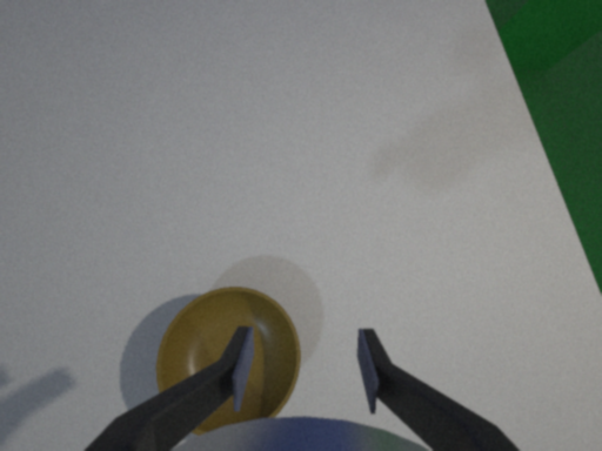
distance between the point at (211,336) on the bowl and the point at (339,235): 141 millimetres
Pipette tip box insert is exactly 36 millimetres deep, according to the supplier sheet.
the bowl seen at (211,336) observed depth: 240 millimetres
